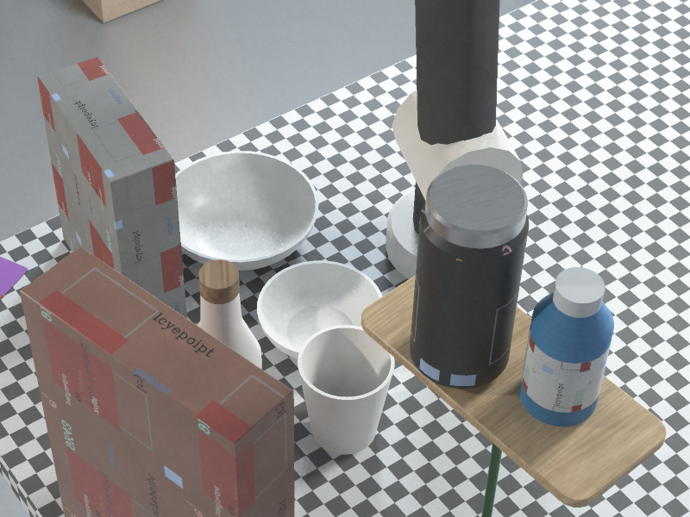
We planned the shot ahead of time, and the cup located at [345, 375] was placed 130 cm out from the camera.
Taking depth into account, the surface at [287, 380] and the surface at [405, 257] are 16.6 cm apart.
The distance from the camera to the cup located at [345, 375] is 130 cm.
